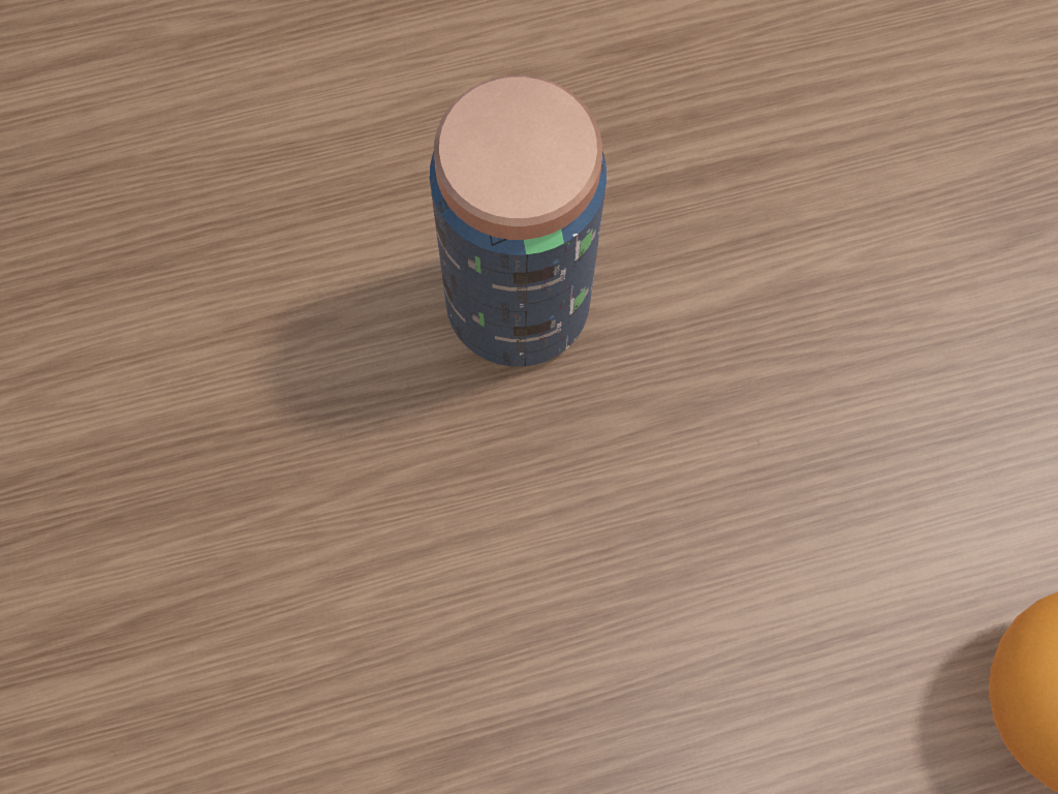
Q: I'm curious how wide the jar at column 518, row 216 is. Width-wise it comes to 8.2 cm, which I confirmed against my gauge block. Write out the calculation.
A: Physical size ≈ 8.2 cm (your figure)
So the width is 8.2 cm.
